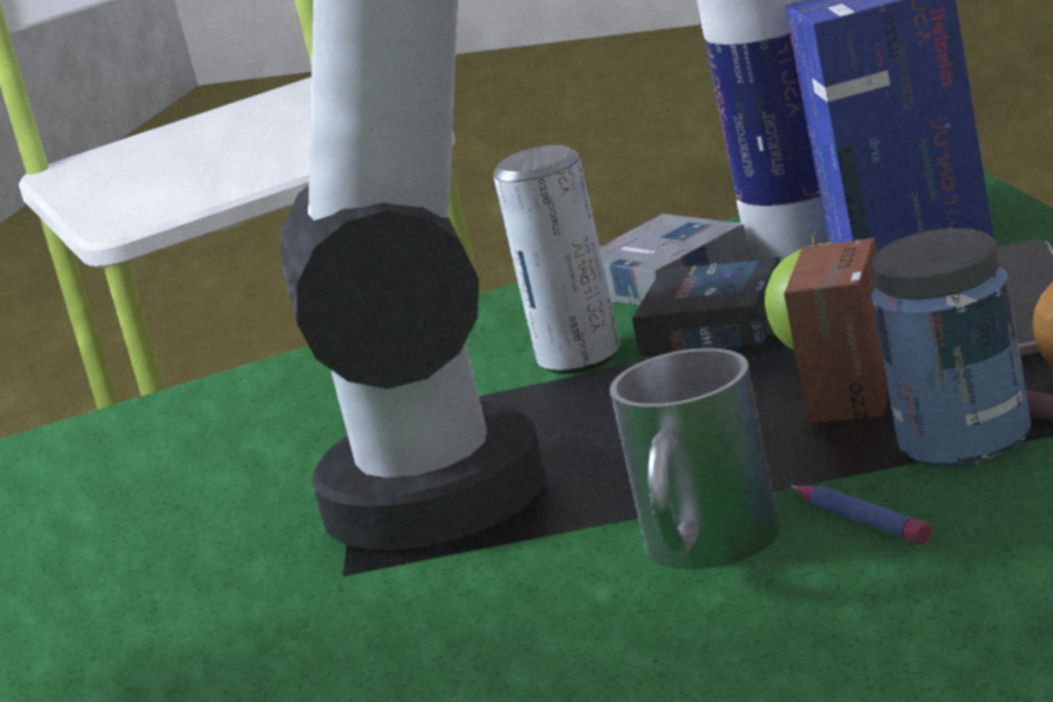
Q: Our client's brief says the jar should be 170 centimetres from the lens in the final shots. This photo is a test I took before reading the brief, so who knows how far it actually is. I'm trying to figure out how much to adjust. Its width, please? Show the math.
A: Depth ≈ 131.8 cm
Edge pixels: (883, 359), (1016, 337)
Apparent size = √((1016 − 883)² + (359 − 337)²) = 135 px
Focal length ≈ 2570 px
Actual size = depth × apparent size / focal length = 131.8 × 135 / 2570 = 6.9 cm
